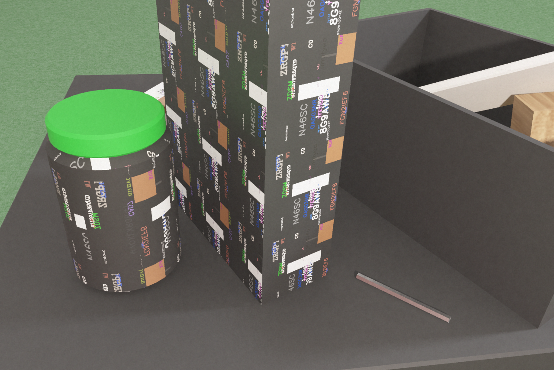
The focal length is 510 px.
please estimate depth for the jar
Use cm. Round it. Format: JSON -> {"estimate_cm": 30}
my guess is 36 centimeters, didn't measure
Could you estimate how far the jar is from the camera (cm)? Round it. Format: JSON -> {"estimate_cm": 30}
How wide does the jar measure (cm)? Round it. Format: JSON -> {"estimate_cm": 7}
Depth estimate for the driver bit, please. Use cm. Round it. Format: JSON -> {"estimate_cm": 36}
